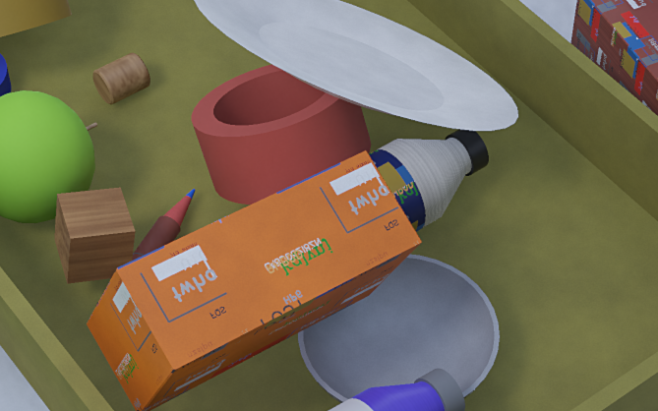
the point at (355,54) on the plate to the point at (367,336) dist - 19cm
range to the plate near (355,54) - 105cm
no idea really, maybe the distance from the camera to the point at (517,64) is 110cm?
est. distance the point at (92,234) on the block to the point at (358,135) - 17cm
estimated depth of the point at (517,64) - 111cm
